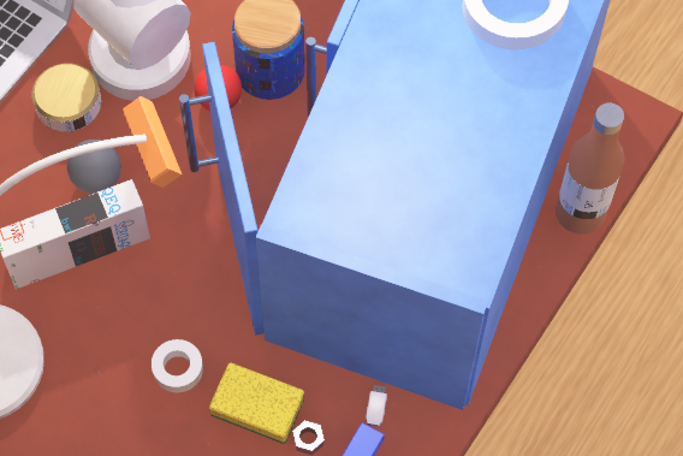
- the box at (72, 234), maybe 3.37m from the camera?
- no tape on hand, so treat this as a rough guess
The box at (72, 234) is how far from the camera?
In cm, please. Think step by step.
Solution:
True span ≈ 17.5 cm
Edge pixels: (3, 260), (143, 208)
Span in pixels = sqrt((143 - 3)^2 + (260 - 208)^2) = 149 px
Focal length ≈ 1680 px
Distance from the camera = focal length * true span / span in pixels = 1680 * 17.5 / 149 = 197.3 cm
